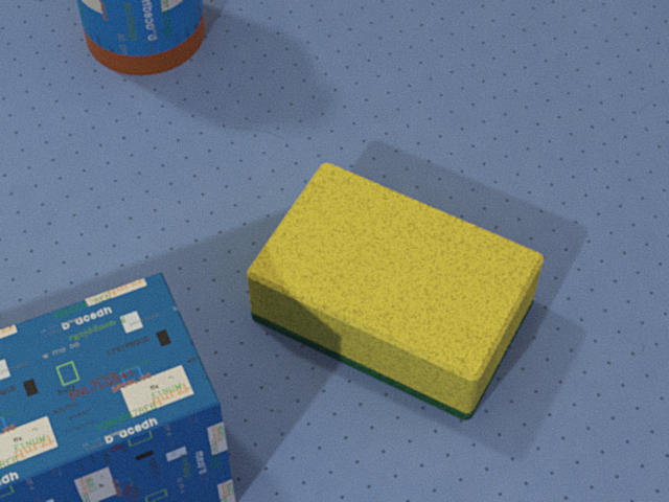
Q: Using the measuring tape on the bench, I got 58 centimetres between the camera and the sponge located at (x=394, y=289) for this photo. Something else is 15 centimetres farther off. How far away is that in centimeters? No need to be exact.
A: 73 centimetres
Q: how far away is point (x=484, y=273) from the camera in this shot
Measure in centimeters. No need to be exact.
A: about 58 centimetres
